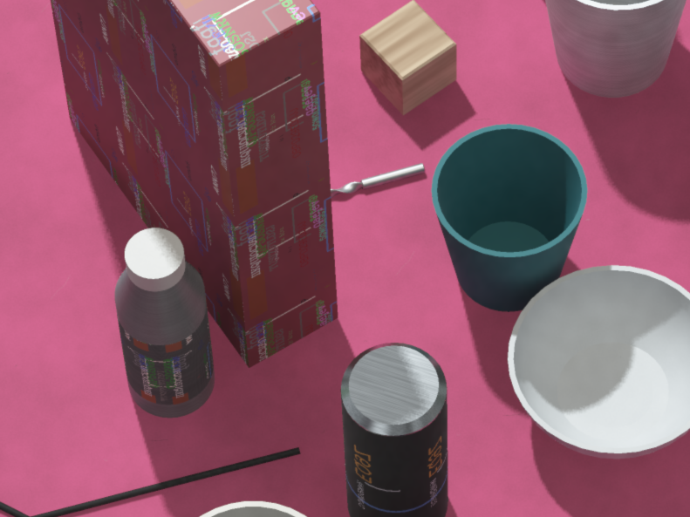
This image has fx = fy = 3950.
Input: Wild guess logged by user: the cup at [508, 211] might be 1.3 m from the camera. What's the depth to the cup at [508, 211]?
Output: 2.17 m.
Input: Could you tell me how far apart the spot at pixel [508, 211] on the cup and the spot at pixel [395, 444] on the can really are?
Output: 0.24 m.
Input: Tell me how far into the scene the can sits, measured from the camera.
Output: 1.97 m.
